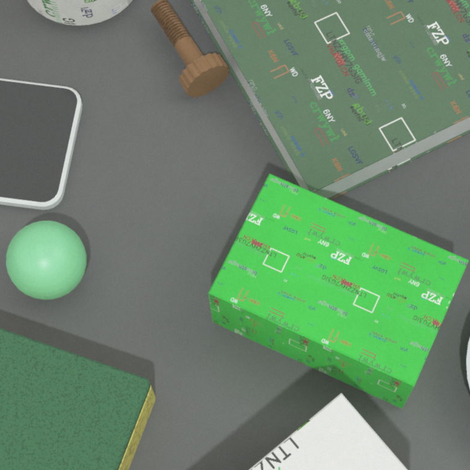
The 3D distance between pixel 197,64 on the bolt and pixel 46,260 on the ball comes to 14.5 centimeters.
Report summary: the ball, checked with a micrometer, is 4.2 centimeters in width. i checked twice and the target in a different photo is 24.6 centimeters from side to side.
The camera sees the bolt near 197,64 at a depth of 66.4 centimeters.
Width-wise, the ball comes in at 4.2 centimeters.
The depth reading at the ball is 60.9 centimeters.
